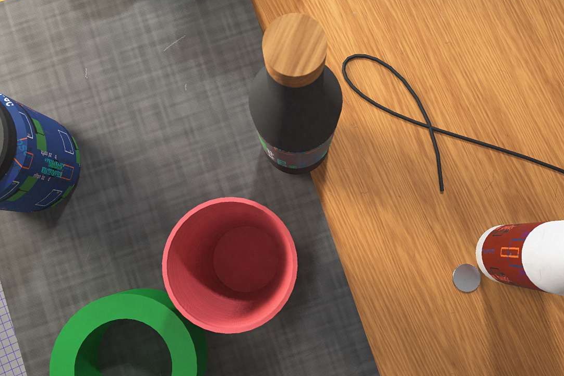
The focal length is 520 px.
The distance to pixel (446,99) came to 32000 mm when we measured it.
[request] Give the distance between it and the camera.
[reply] That 32000 mm doesn't fit this picture. I'd estimate 468 mm.
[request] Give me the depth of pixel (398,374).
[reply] 445 mm
